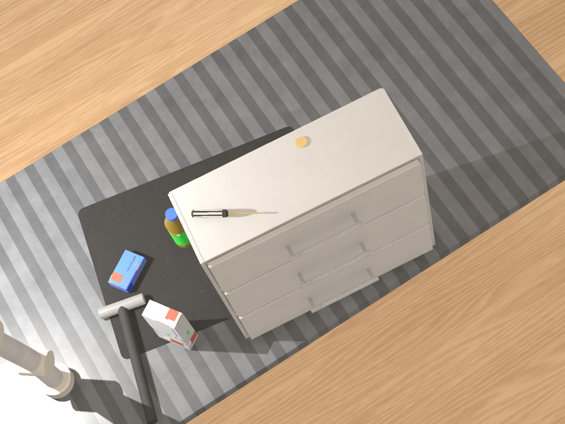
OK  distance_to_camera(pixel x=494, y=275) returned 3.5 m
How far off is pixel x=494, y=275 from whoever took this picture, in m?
3.5 m
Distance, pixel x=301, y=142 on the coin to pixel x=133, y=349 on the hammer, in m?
about 0.7 m
